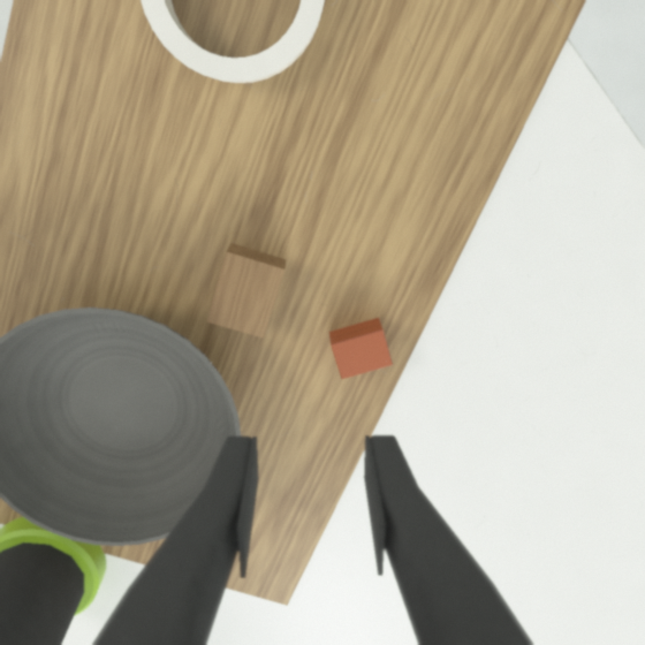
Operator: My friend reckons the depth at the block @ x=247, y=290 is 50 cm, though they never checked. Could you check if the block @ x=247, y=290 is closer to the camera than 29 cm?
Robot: No
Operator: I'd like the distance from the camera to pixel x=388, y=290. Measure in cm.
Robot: 40.4 cm
